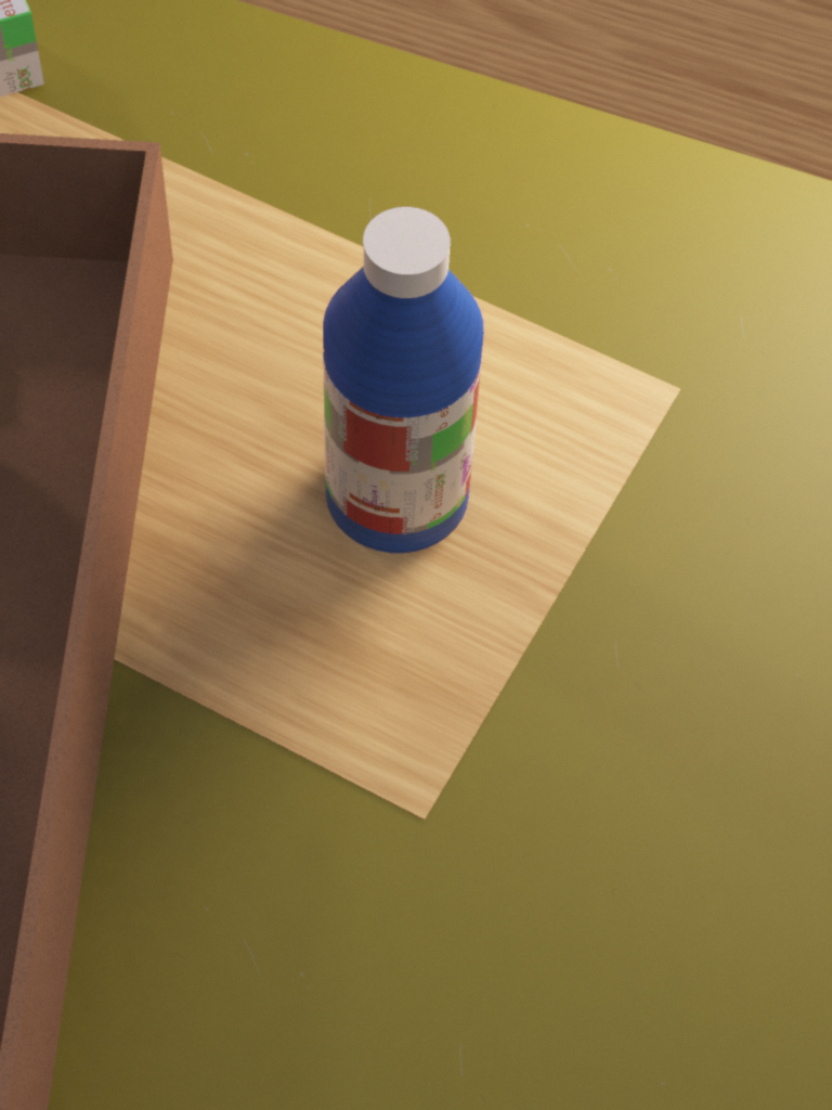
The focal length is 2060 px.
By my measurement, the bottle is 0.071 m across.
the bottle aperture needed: 0.071 m
